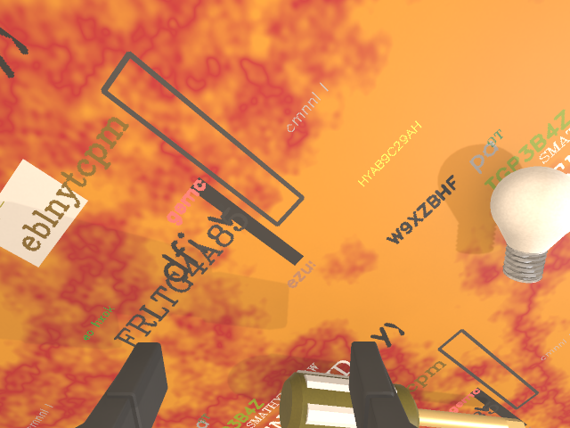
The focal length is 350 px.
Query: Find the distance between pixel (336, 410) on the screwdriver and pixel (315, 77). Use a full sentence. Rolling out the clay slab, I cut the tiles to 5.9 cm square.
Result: A straight line from pixel (336, 410) on the screwdriver to pixel (315, 77) would be 11.5 cm long.
